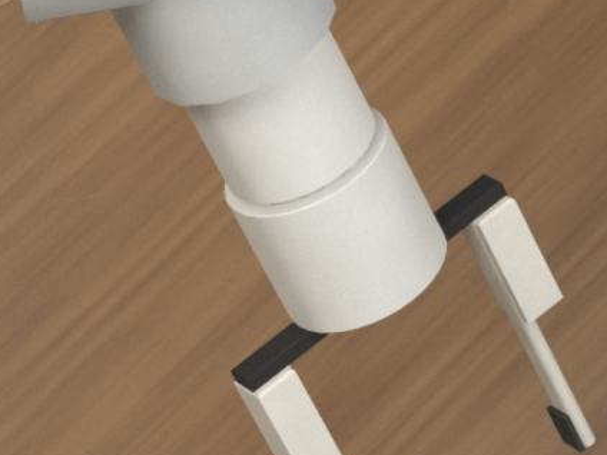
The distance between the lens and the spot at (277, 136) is 127 cm.
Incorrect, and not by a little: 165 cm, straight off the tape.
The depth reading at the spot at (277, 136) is 165 cm.
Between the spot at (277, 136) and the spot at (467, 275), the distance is 43 cm.
